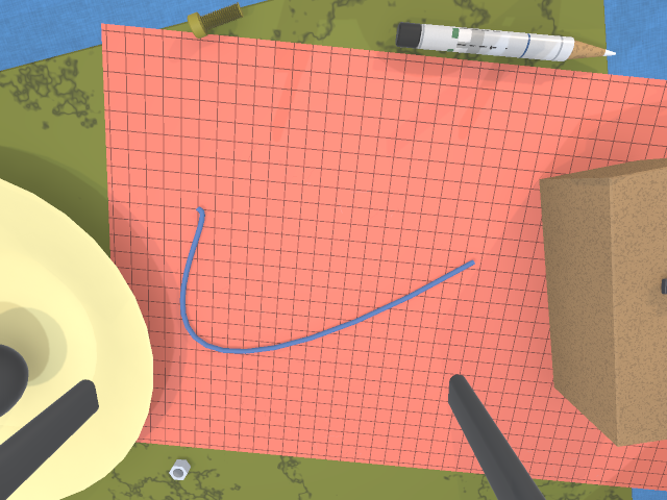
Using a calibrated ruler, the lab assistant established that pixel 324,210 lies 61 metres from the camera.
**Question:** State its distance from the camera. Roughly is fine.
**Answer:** About 0.23 metres, going by the photo. Is 61 metres a typo?

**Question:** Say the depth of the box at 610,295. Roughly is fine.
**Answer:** 0.18 metres

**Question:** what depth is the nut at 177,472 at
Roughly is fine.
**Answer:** 0.27 metres

